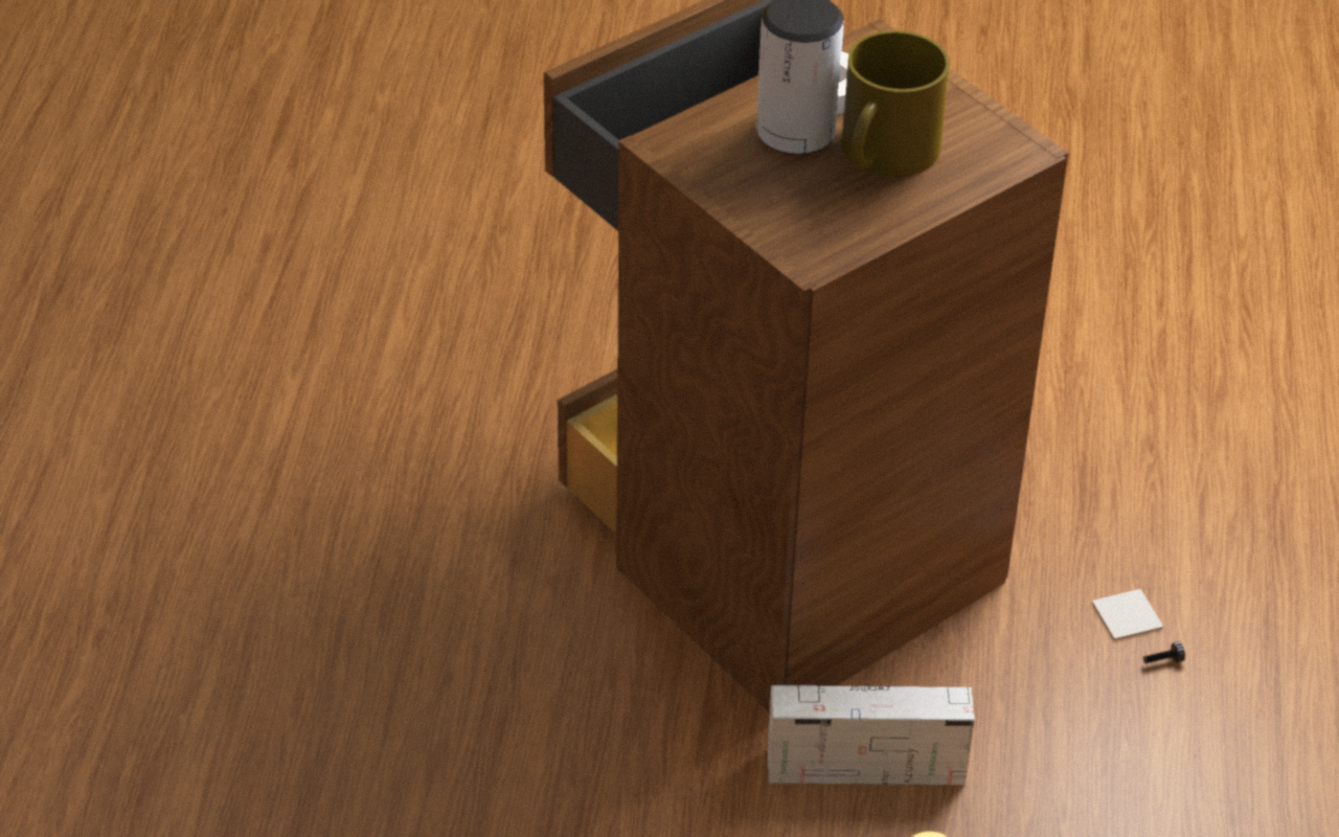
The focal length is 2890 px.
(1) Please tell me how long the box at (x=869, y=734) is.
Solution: The longest visible dimension of the box at (x=869, y=734) is 0.18 m.
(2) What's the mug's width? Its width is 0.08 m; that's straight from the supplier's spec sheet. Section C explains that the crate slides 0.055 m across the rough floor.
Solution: The mug has a width of 0.08 m.
